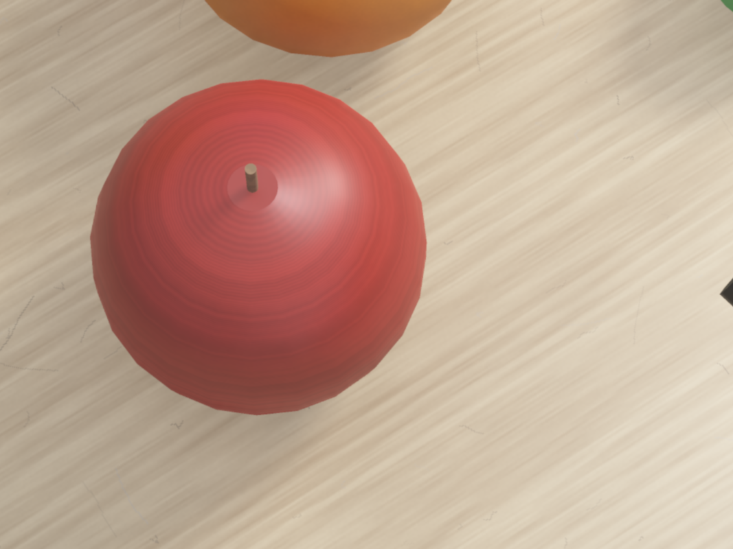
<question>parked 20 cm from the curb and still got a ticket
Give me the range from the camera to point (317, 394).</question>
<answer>Close to 59.7 cm.</answer>
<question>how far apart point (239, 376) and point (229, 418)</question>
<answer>Straight line: 4.9 cm.</answer>
